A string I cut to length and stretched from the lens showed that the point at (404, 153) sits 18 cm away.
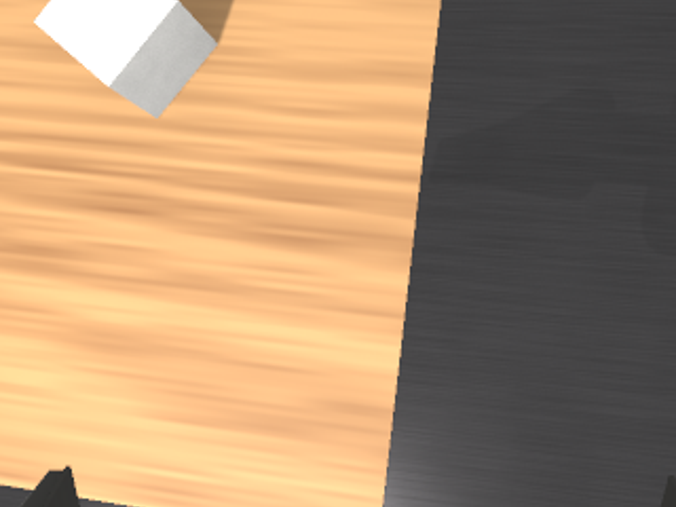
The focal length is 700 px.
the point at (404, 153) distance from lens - 18 cm
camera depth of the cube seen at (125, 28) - 17 cm
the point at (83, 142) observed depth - 19.8 cm
